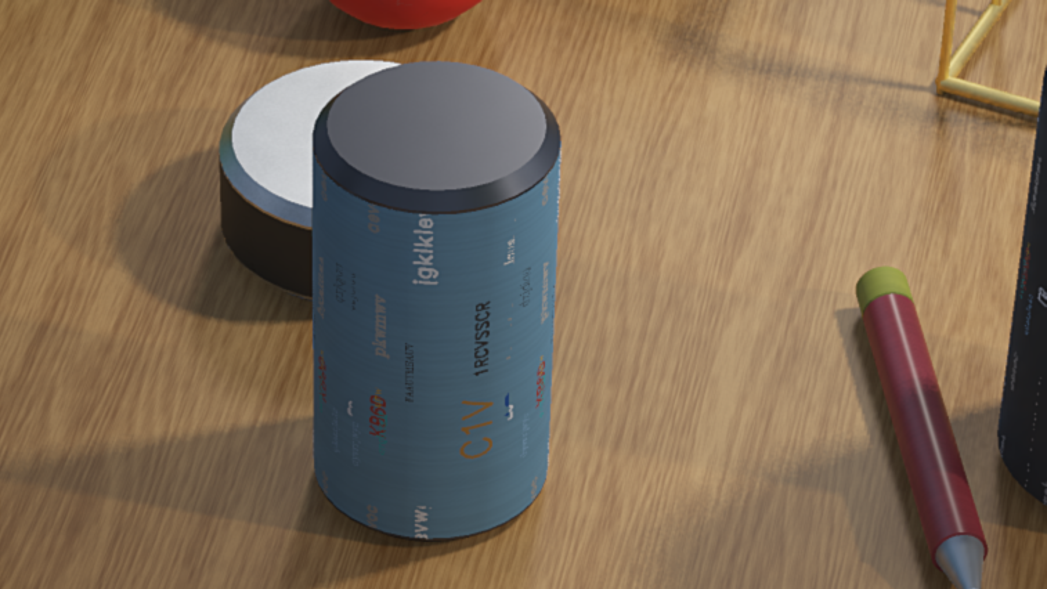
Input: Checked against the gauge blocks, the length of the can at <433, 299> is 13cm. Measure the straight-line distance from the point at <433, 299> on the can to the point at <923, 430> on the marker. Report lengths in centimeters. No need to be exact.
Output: 16cm.
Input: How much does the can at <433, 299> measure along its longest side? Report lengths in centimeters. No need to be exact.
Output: 13cm.
